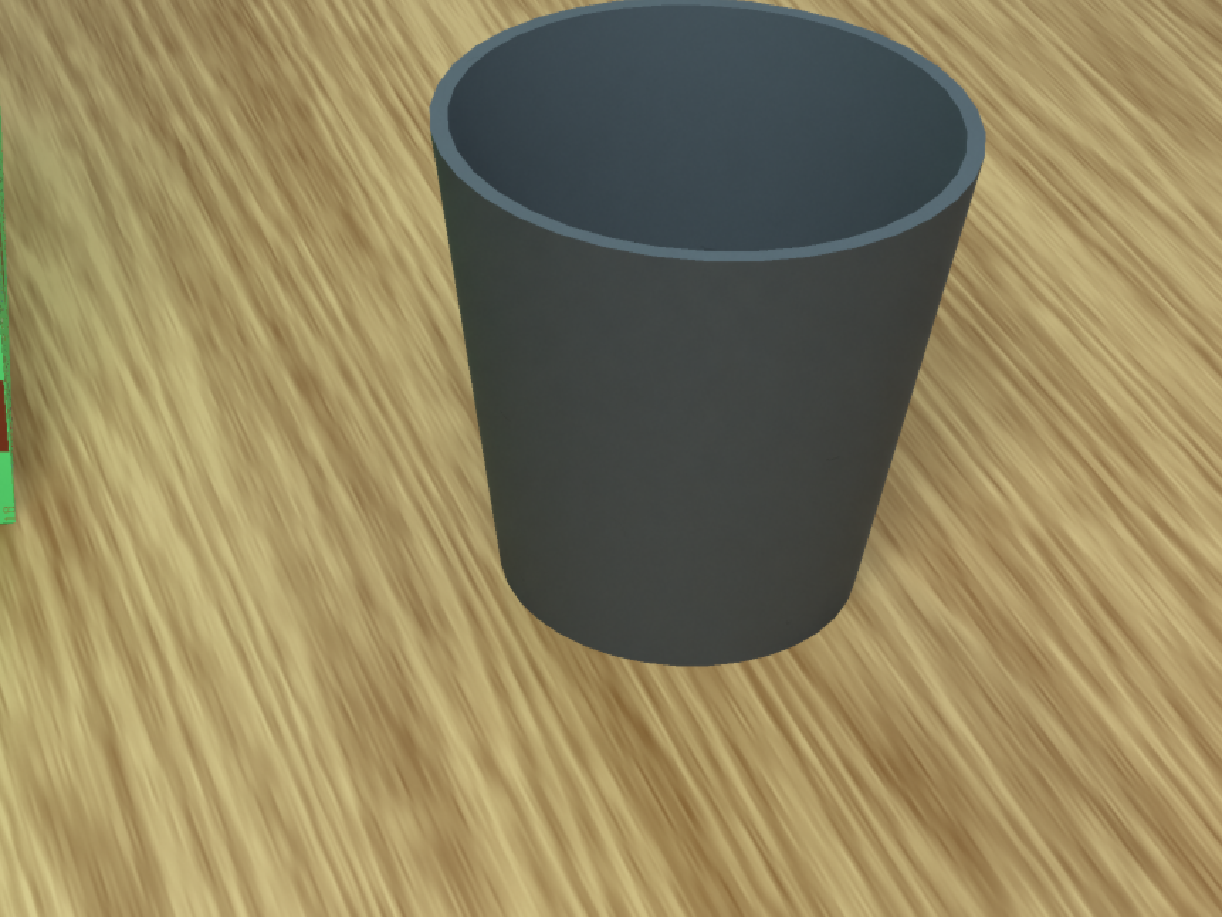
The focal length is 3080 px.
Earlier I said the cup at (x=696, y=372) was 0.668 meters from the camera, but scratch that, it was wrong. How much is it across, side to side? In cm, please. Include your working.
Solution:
Depth ~ 50.5 cm
Edges: (450, 253), (911, 394)
Apparent size = sqrt((911 - 450)**2 + (394 - 253)**2) = 482 px
Actual size = depth * apparent size / focal length = 50.5 * 482 / 3080 = 7.9 cm
